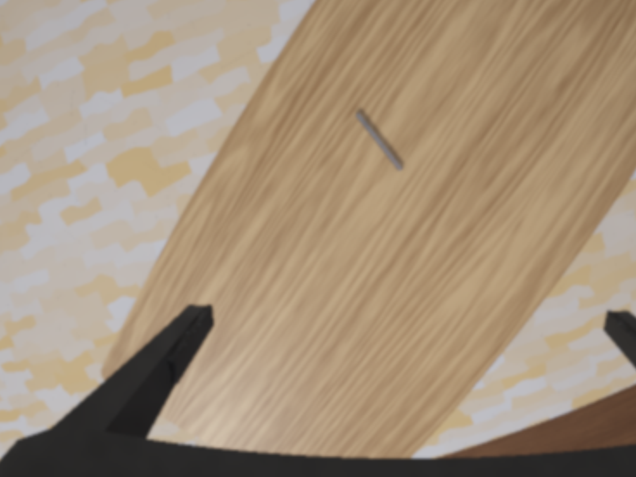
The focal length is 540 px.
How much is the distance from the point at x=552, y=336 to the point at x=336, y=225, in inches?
8.5
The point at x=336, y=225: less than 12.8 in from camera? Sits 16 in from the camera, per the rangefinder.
No.
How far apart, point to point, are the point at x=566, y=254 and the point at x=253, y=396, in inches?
11.4
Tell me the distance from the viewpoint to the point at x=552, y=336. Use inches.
16.7
